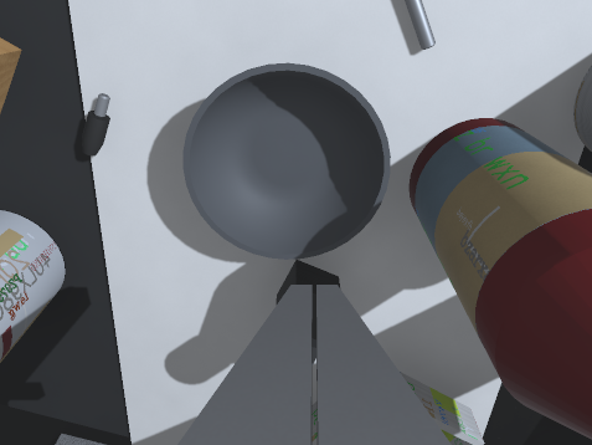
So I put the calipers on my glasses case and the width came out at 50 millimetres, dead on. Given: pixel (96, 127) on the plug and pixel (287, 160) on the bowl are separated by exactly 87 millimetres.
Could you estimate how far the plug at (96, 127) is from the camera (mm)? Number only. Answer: 204
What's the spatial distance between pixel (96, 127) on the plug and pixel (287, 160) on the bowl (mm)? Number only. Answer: 87
